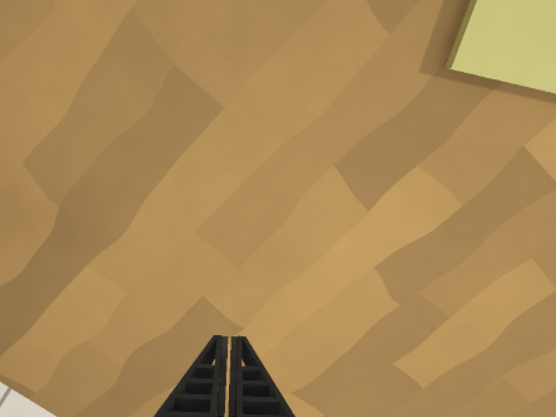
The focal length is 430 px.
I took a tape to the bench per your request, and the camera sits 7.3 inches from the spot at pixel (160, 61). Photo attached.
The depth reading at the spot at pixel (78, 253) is 8.5 inches.
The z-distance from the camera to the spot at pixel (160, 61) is 7.3 inches.
